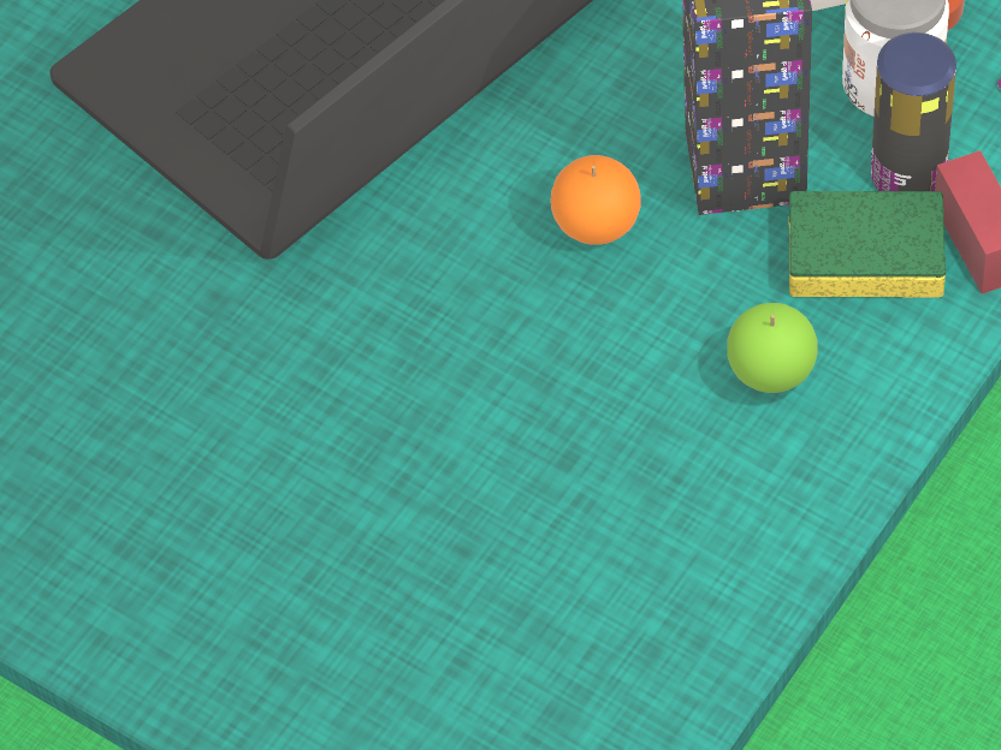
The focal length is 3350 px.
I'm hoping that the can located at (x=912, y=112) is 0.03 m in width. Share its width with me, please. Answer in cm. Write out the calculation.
Distance from the camera: about 225.4 cm
Endpoints: (875, 110), (951, 114)
Apparent size = sqrt((951 - 875)^2 + (114 - 110)^2) = 76 px
Real size = distance from the camera * apparent size / focal length = 225.4 * 76 / 3350 = 5.1 cm
